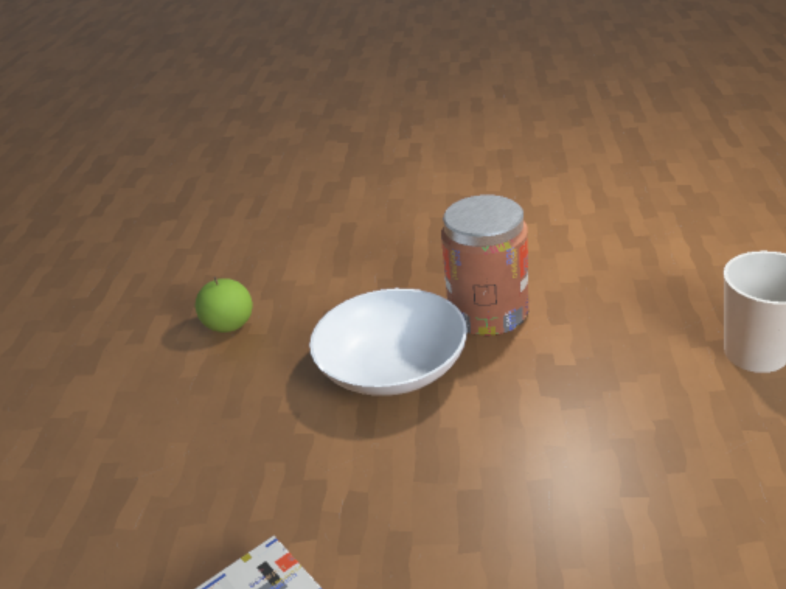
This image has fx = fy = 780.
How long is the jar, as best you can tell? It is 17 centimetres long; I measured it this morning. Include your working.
True size ≈ 17.0 cm (your figure)
There's nothing to calculate: the length is 17.0 cm.
